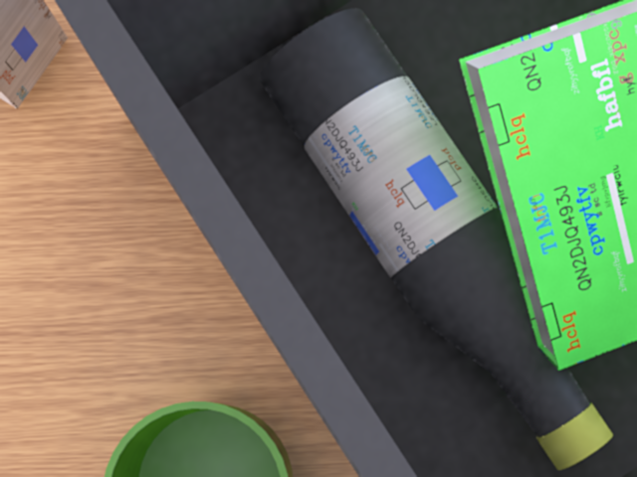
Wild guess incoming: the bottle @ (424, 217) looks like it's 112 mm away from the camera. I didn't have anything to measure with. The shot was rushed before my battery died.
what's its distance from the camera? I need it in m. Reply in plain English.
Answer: The bottle @ (424, 217) has a depth from the camera of 0.523 m.
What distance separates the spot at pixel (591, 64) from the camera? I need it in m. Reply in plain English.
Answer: Relative to the camera, the spot at pixel (591, 64) sits at a depth of 0.466 m.
